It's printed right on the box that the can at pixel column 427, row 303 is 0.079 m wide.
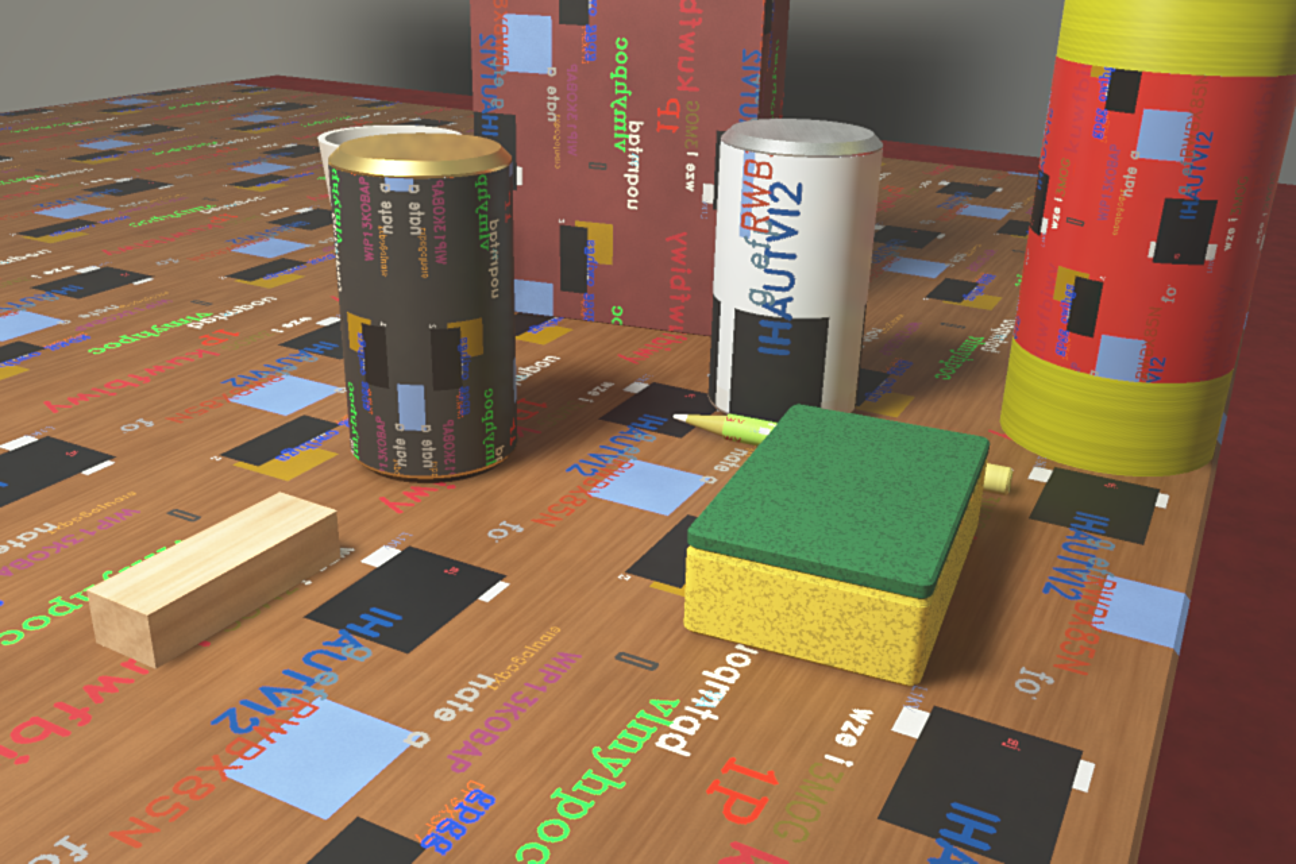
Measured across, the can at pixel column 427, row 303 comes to 0.079 m.
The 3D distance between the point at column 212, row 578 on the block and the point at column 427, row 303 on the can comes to 0.157 m.
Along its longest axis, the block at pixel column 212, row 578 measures 0.101 m.
